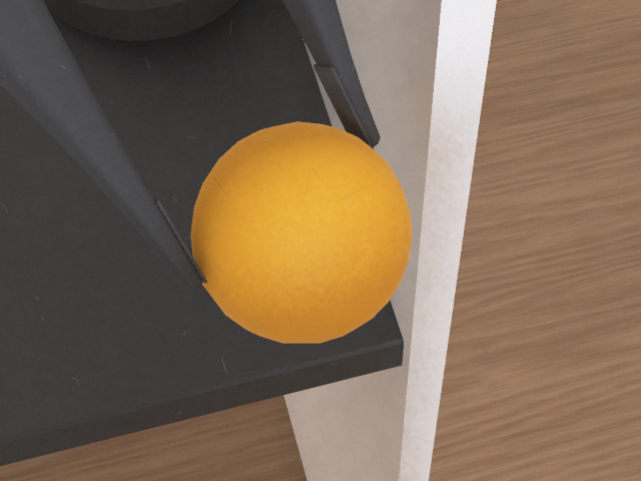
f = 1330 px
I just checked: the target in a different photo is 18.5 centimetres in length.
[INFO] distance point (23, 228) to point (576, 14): 143.5 centimetres.
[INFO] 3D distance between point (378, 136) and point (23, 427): 28.3 centimetres.
